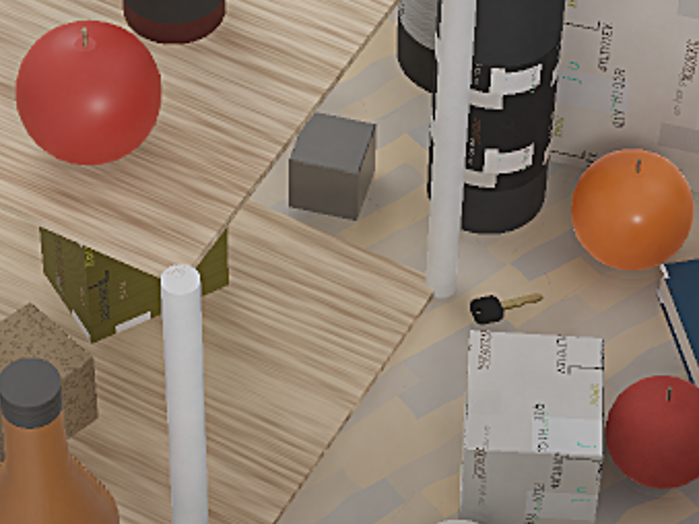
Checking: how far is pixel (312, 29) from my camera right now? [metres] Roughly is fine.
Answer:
roughly 1.5 metres
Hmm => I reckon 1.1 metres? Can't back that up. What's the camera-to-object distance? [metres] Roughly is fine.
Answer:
roughly 1.5 metres
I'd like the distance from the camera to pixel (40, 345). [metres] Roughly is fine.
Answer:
roughly 1.7 metres
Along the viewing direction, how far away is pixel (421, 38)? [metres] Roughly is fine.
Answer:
roughly 1.9 metres
